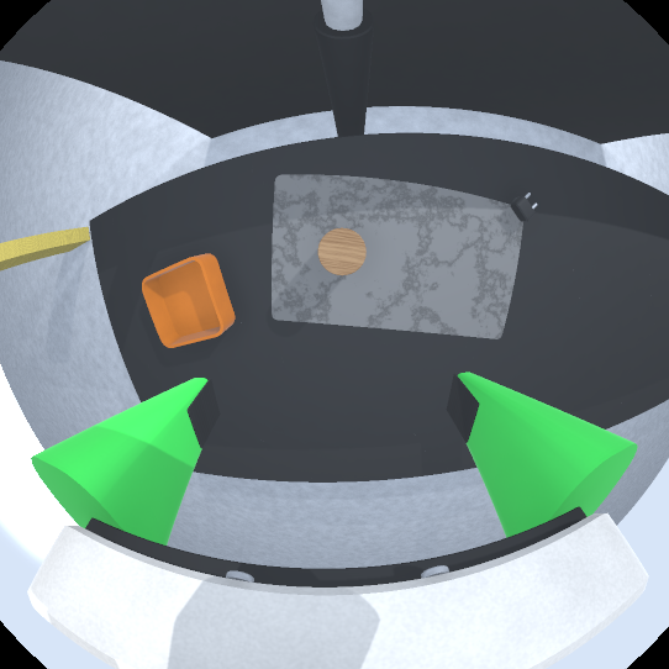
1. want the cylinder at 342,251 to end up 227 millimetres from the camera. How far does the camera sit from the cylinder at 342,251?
289 millimetres
